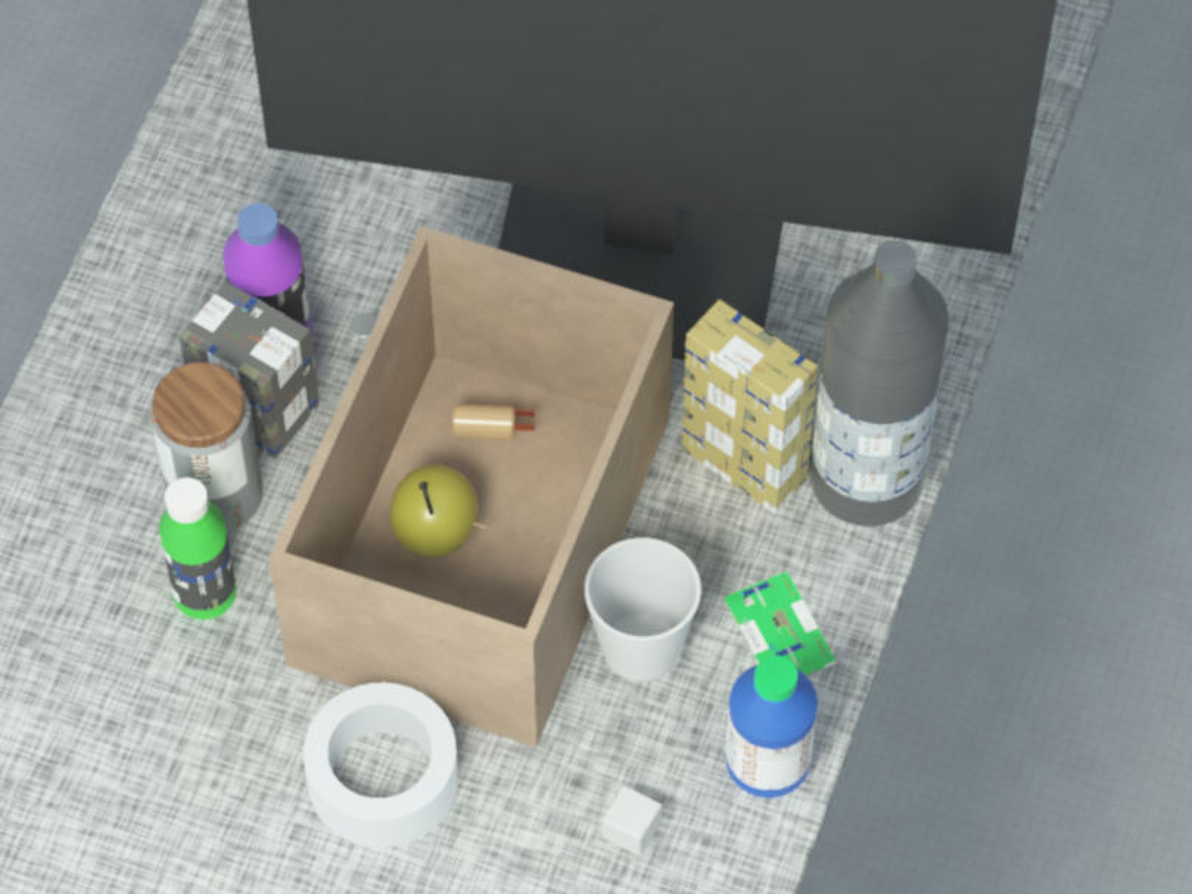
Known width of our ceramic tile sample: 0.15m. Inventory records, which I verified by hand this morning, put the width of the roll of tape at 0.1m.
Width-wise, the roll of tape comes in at 0.1m.
